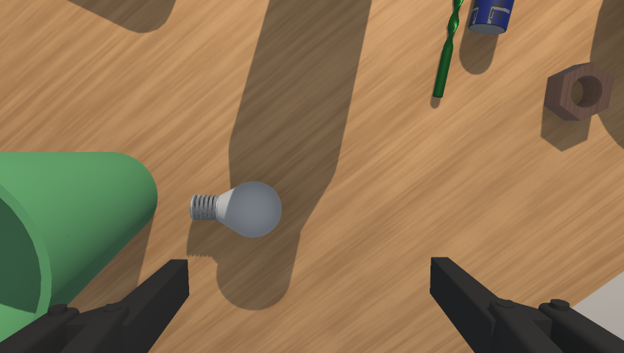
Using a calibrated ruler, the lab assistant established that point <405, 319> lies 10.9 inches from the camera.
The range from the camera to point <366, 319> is 10.9 inches.
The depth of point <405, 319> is 10.9 inches.
